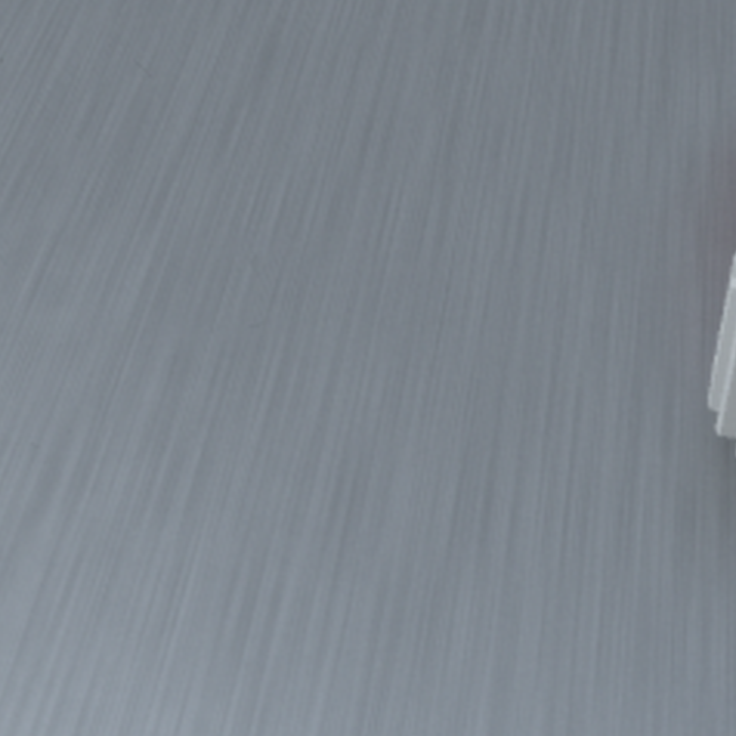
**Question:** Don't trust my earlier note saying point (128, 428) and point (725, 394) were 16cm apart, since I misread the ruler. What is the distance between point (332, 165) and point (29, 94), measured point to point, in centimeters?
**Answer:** 5.4cm

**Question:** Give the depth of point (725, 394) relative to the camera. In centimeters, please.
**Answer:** 18.6cm

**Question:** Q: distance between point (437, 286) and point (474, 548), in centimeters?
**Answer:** 4.7cm

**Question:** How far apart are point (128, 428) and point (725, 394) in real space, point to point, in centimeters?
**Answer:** 8cm

